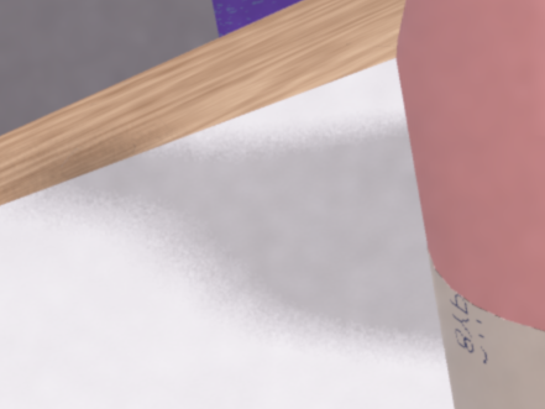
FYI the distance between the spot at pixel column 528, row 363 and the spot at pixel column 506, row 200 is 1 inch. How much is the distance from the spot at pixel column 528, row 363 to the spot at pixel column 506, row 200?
1 inch, as you mentioned.
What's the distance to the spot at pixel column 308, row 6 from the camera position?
It's 35.9 inches away.
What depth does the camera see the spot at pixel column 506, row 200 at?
It's 14.6 inches away.
